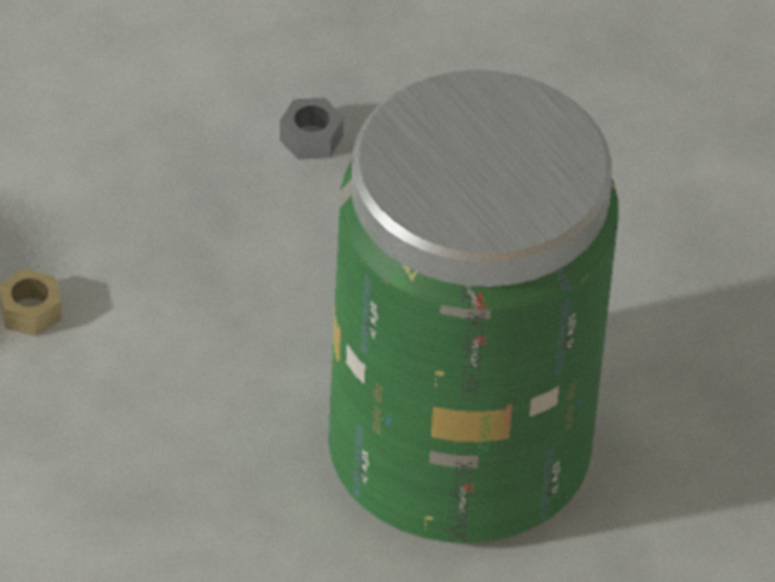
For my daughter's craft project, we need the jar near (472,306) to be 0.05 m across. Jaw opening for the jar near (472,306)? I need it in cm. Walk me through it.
Depth ~ 156.8 cm
Edge pixels: (335, 296), (606, 316)
Size in the image = sqrt((606 - 335)**2 + (316 - 296)**2) = 272 px
Focal length ~ 5020 px
Physical size = depth * size in the image / focal length = 156.8 * 272 / 5020 = 8.5 cm
